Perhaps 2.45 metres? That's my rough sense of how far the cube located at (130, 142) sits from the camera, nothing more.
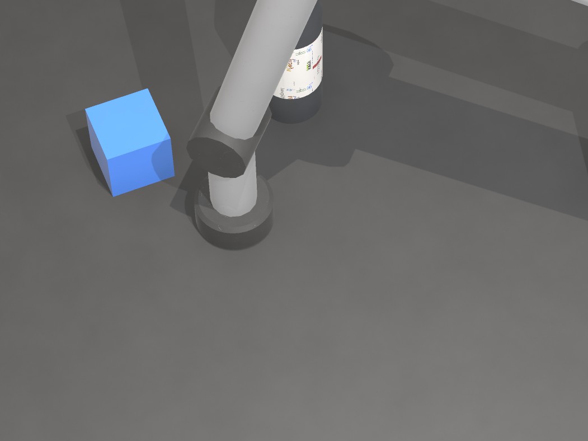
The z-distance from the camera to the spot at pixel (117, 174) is 1.83 metres.
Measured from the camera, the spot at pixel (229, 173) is 1.72 metres away.
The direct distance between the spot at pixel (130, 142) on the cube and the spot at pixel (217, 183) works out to 0.1 metres.
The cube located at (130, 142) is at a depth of 1.81 metres.
